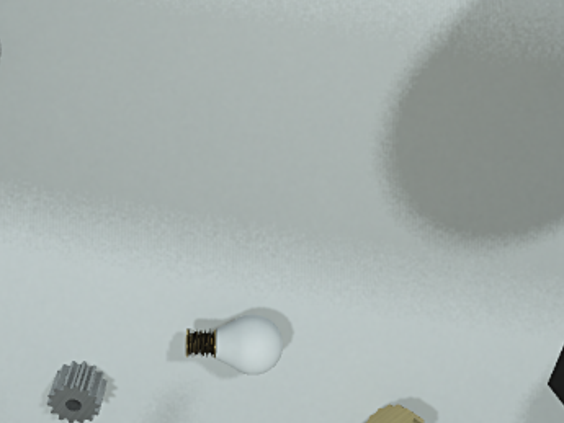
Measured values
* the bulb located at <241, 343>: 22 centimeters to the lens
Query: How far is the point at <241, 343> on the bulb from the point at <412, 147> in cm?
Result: 10 centimeters
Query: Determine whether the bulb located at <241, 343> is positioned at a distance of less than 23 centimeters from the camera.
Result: yep
